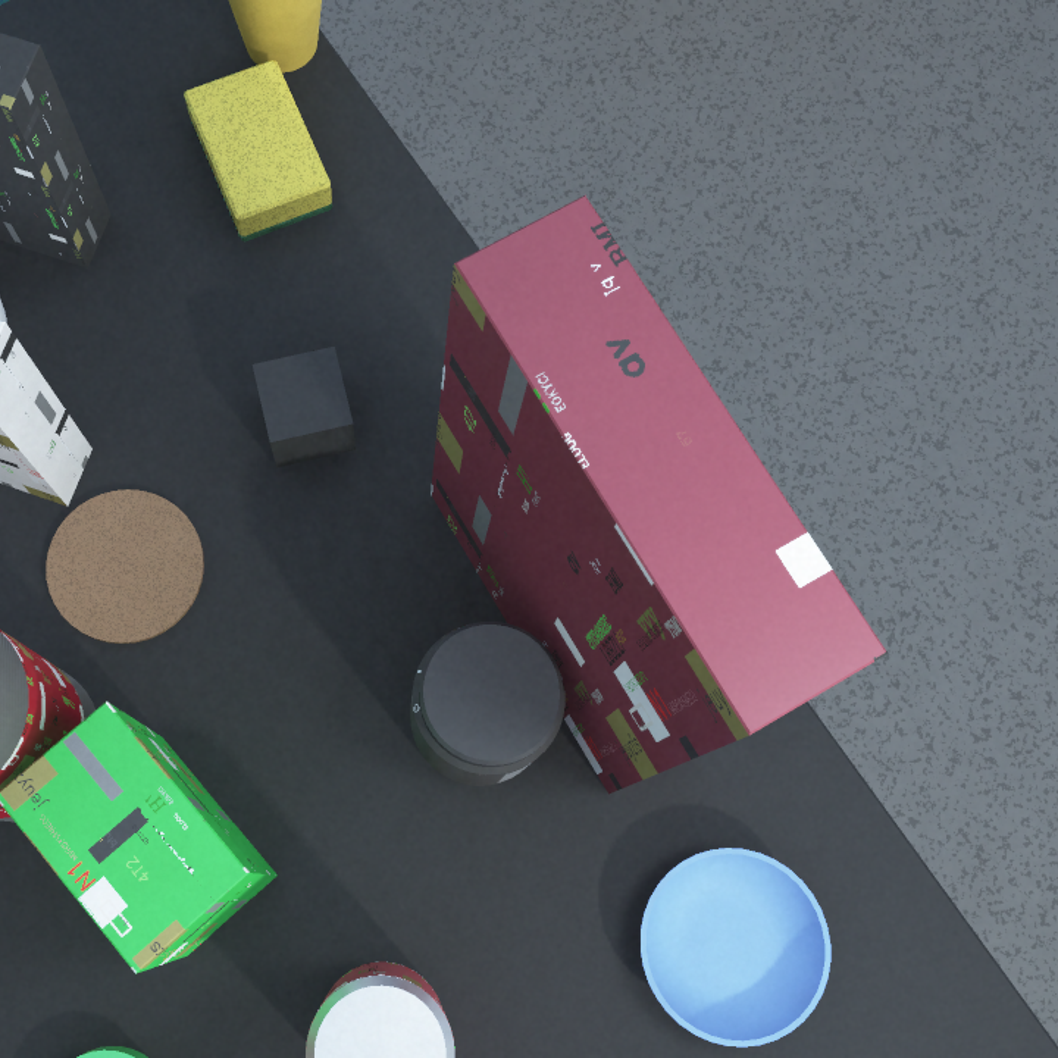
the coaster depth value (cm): 77.7
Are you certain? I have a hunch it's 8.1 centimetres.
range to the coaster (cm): 77.7
